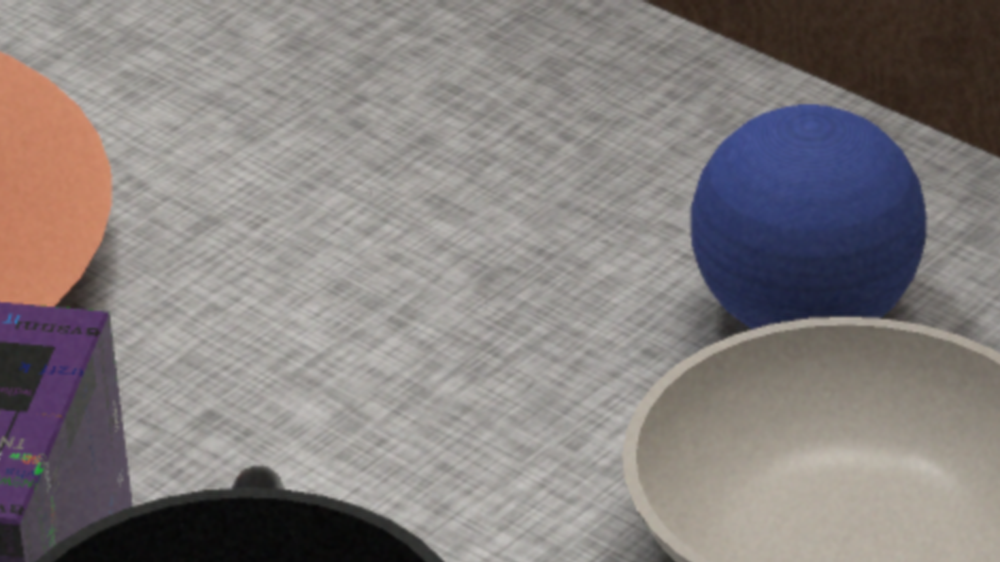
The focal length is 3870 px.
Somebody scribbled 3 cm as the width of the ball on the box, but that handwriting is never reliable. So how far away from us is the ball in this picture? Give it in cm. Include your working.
Physical size ≈ 5.5 cm
Edge pixels: (692, 224), (923, 204)
Size in the image = √((923 - 692)² + (224 - 204)²) = 232 px
Distance from the camera = focal length · physical size / size in the image = 3870 · 5.5 / 232 = 91.7 cm
